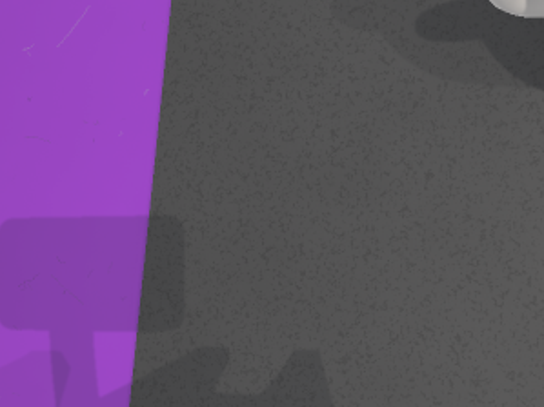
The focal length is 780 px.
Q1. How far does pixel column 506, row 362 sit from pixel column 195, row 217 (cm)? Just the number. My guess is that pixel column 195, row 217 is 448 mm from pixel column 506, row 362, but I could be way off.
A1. 13.5

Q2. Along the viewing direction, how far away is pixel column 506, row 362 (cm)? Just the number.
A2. 26.5

